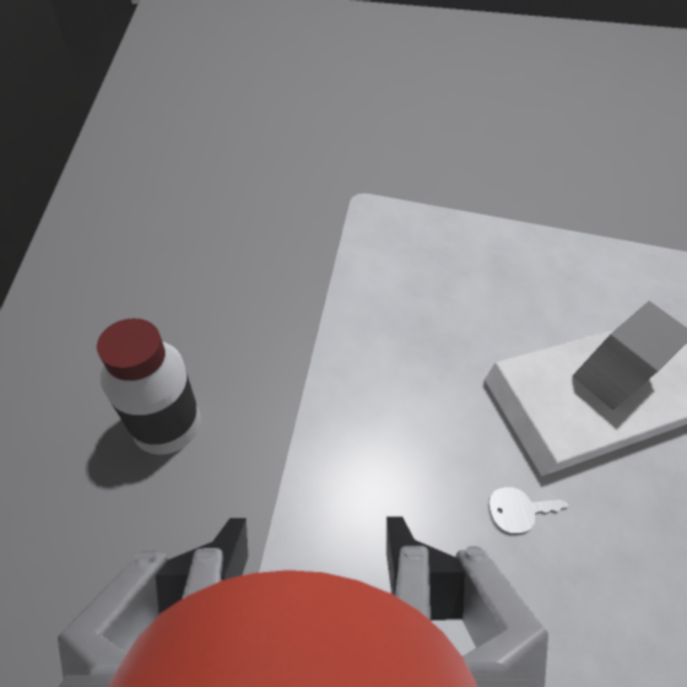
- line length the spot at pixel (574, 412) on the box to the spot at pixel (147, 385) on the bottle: 26 centimeters
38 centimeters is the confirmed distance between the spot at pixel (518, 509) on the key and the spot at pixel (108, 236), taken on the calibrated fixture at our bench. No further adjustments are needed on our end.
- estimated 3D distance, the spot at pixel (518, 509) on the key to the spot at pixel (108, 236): 38 centimeters
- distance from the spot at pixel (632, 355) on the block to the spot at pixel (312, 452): 21 centimeters
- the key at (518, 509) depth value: 30 centimeters
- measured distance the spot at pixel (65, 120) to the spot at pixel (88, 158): 42 centimeters
